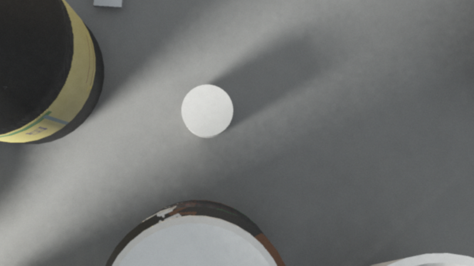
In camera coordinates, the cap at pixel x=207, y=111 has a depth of 48.9 cm.
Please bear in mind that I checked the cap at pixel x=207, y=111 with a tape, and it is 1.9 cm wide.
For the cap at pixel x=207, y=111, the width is 1.9 cm.
